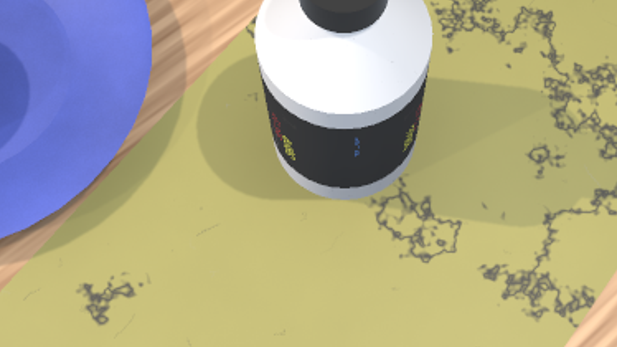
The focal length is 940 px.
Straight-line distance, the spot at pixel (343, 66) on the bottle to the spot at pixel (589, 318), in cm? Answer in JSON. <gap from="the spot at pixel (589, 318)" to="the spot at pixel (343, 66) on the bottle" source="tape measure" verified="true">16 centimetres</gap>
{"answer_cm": 16}
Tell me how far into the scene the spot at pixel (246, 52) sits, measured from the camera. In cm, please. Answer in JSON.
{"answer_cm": 44}
